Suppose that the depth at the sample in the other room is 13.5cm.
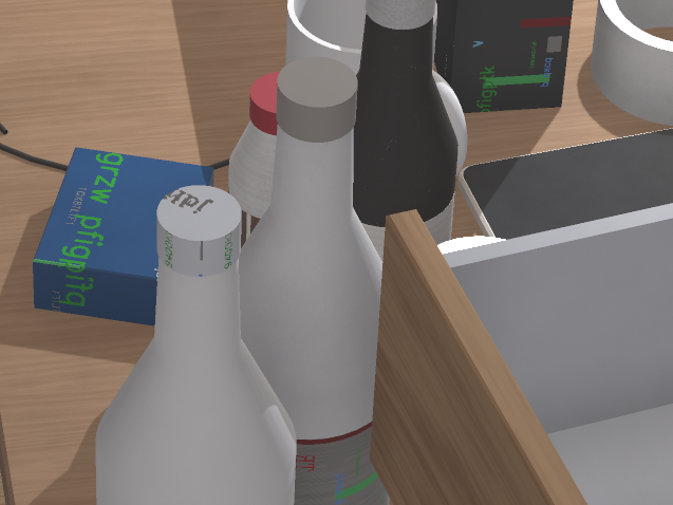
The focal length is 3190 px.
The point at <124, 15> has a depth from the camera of 170.2cm.
